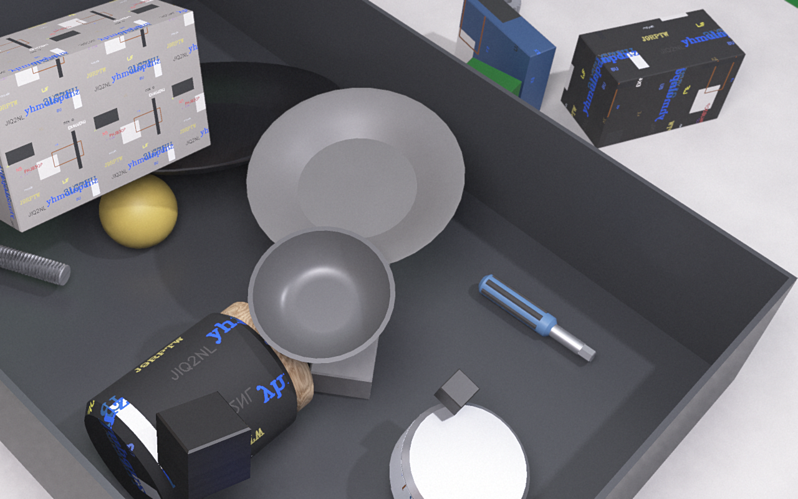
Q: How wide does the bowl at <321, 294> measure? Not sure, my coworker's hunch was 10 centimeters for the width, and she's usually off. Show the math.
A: Distance ~ 62.3 cm
Endpoints: (248, 295), (394, 295)
Size in the image = 394 - 248 = 146 px
Focal length ~ 1020 px
Actual size = distance * size in the image / focal length = 62.3 * 146 / 1020 = 8.9 cm
